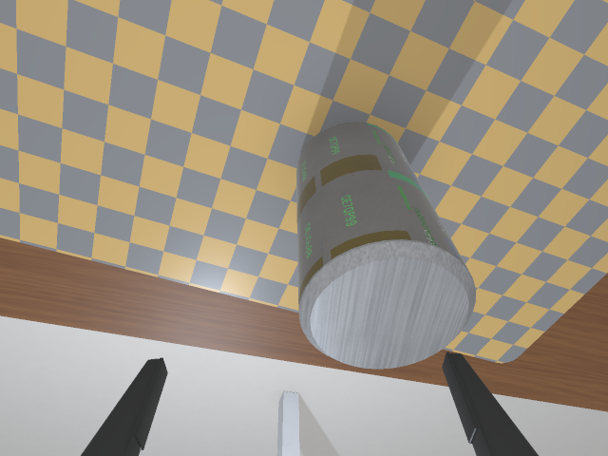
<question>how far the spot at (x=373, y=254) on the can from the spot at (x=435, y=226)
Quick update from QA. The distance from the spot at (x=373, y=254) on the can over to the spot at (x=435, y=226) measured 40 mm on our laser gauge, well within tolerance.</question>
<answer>40 mm</answer>
